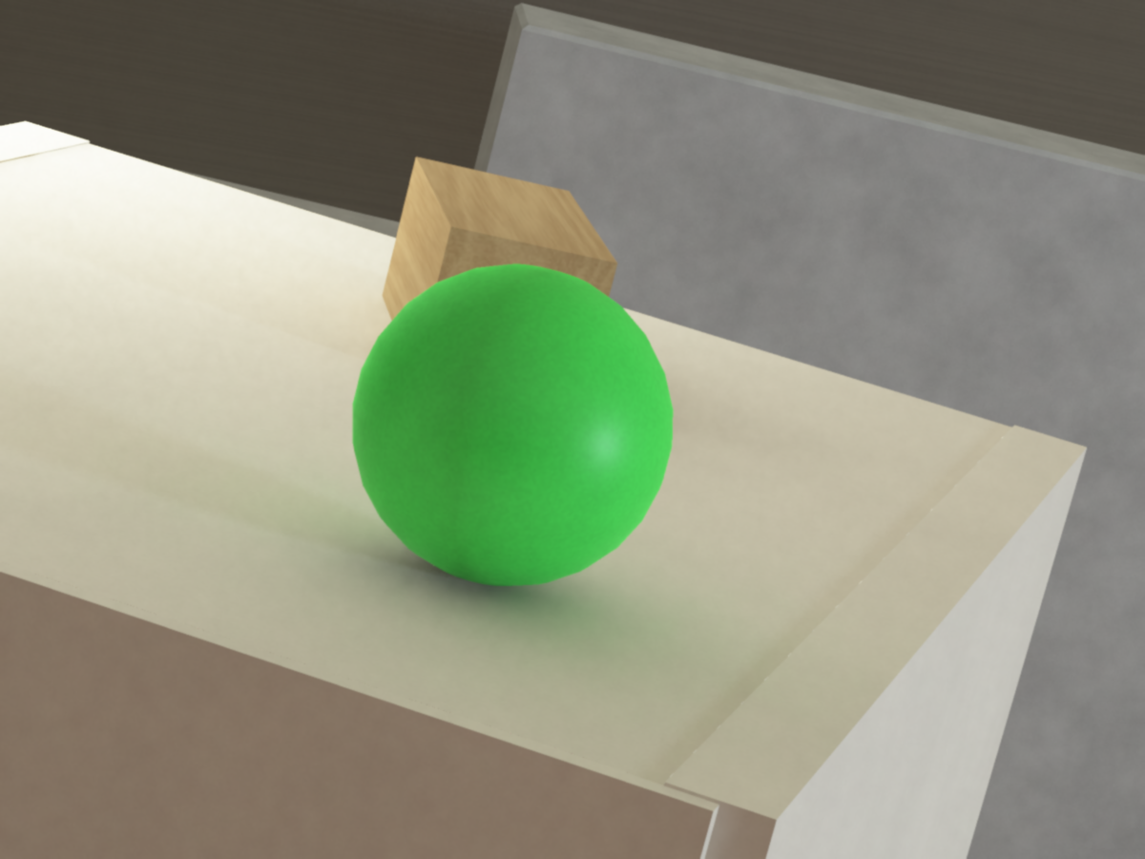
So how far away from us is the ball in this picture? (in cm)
Approx. 53.4 centimetres.
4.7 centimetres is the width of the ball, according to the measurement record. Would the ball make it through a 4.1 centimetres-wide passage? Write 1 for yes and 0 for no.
0
